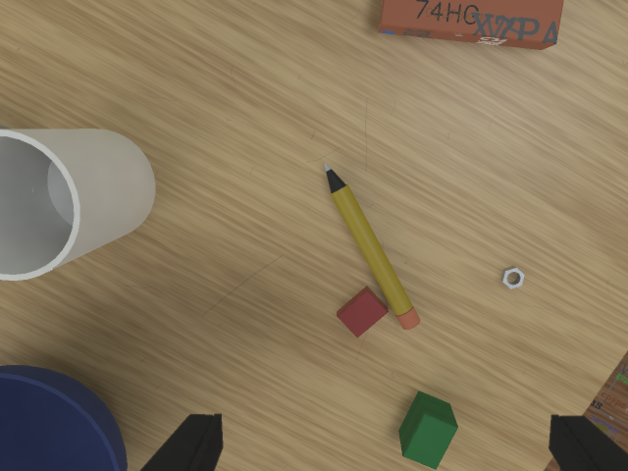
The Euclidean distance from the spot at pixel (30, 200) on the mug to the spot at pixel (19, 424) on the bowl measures 16.9cm.
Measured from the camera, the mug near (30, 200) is 35.5cm away.
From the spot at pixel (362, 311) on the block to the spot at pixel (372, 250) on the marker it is 4.2cm.
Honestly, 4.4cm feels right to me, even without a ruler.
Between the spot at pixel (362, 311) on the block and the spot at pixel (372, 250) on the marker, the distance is 4.2cm.
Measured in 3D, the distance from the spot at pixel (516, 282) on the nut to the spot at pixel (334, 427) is 16.3cm.
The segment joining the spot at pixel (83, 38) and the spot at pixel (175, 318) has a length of 19cm.
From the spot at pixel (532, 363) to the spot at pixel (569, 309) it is 4.5cm.
